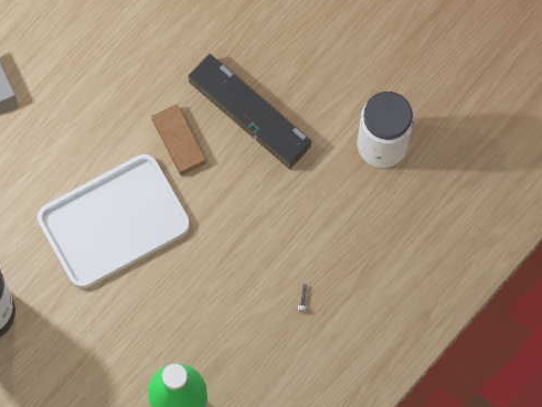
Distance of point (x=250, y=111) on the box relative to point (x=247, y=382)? 0.38 meters.
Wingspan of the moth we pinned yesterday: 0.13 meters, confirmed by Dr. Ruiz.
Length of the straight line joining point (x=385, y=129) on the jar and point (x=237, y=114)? 0.23 meters.
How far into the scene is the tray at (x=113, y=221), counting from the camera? 3.32 meters.
